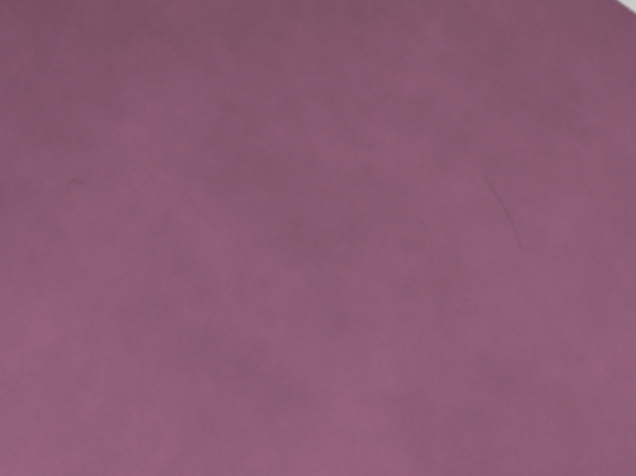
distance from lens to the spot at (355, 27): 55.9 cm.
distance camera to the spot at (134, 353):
46.5 cm
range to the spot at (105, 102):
51.1 cm
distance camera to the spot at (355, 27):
55.9 cm
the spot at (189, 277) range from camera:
48.5 cm
